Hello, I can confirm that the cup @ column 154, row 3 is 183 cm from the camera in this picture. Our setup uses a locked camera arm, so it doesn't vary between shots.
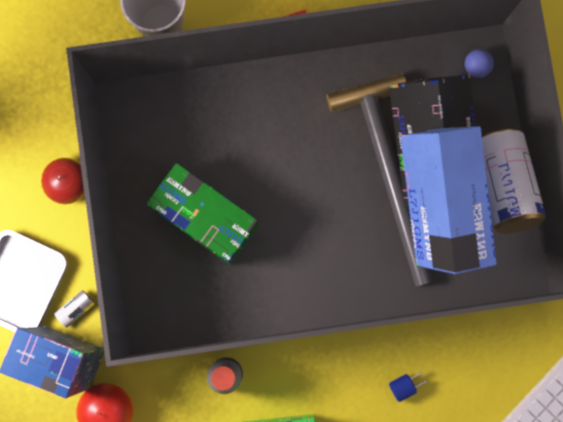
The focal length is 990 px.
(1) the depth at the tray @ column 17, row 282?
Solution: 179 cm.
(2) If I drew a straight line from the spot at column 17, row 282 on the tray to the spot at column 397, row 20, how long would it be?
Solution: 82 cm.
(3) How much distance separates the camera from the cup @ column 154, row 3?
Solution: 183 cm.
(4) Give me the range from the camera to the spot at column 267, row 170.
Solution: 181 cm.
